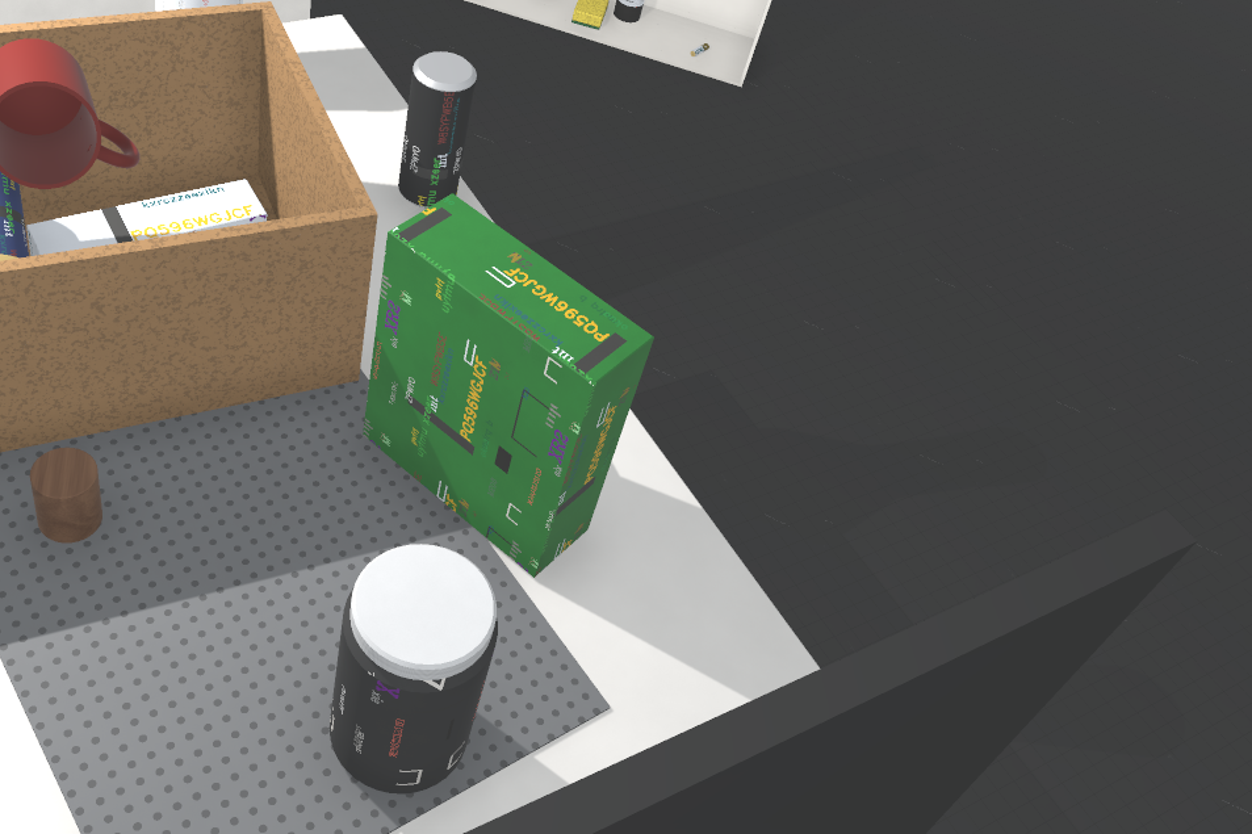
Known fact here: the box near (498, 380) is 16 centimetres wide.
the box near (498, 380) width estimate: 16 centimetres
